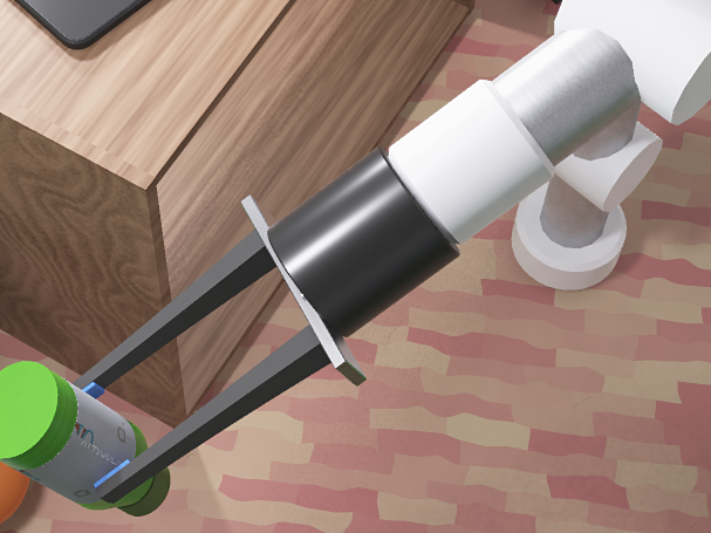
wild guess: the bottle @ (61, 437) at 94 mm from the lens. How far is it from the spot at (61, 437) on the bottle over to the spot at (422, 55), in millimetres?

630 mm

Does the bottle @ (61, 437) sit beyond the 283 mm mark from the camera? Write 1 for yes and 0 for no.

1

